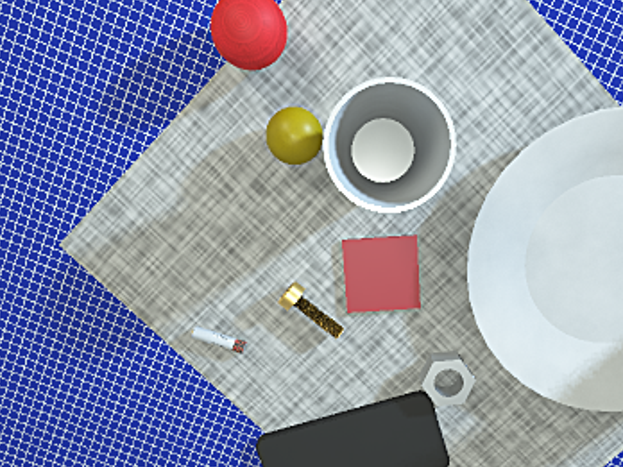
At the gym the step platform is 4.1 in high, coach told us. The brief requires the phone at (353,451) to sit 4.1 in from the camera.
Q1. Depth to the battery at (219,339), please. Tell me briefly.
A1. 17.3 in.

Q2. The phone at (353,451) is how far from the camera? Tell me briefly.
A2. The camera is 17.5 in from the phone at (353,451).

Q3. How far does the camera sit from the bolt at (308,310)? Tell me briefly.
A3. It's roughly 16.6 in from the lens.

